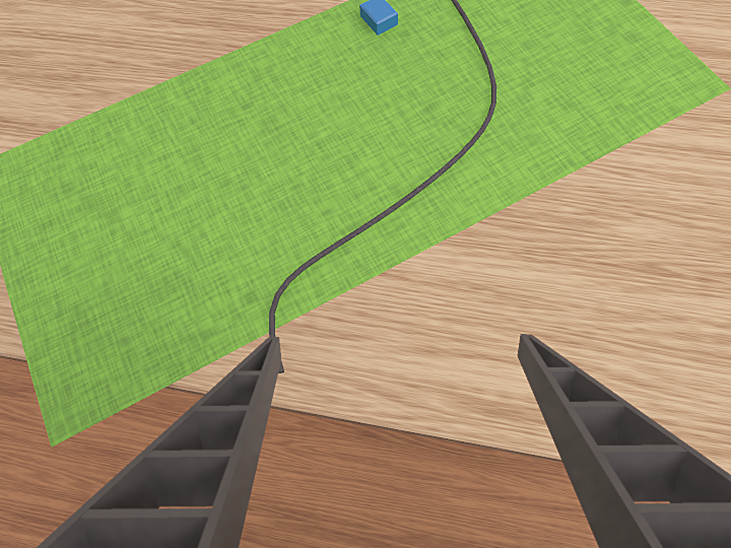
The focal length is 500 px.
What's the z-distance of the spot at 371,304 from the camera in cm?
I'd say 36.9 centimeters.
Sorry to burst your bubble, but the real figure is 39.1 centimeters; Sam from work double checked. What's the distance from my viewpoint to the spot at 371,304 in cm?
The depth is 39.1 centimeters.
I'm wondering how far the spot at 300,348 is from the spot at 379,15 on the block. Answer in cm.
32.8 centimeters
